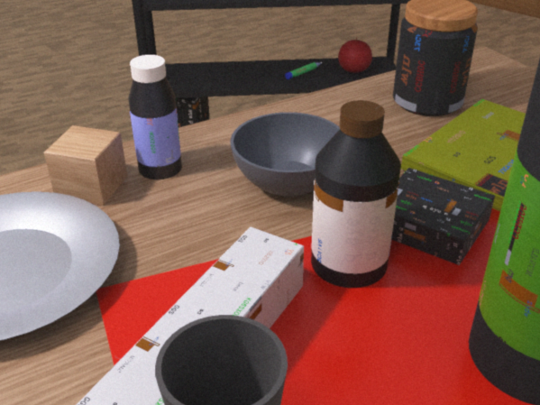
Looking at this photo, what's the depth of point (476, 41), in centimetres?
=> The depth of point (476, 41) is 294.4 cm.
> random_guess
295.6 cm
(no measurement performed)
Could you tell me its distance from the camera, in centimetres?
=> The range from the camera to point (476, 41) is 294.4 cm.
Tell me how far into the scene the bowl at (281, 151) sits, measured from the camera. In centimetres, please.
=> Seen from the camera, the bowl at (281, 151) lies at a depth of 64.7 cm.
